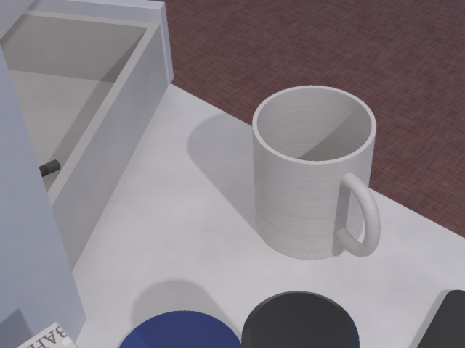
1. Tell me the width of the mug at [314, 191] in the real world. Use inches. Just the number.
3.1
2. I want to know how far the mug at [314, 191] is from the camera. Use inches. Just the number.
18.3
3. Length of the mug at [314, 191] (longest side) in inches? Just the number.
4.9
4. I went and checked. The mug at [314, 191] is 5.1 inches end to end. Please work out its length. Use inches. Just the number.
5.1
